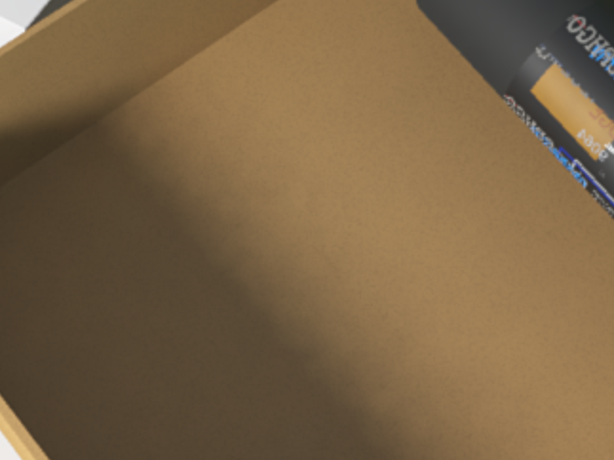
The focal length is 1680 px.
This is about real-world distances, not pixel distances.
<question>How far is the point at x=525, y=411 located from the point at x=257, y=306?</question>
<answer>About 16.7cm.</answer>
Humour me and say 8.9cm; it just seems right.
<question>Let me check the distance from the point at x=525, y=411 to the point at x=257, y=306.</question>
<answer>About 16.7cm.</answer>
